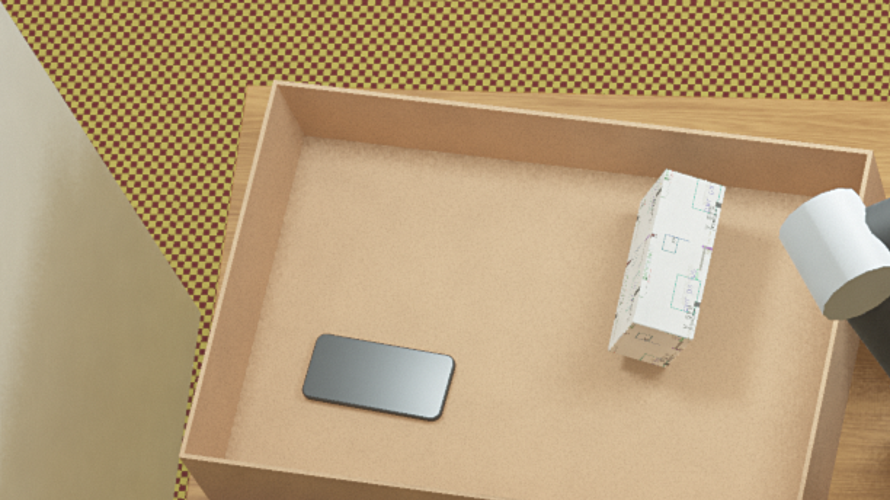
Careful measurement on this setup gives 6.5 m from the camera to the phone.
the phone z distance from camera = 6.5 m
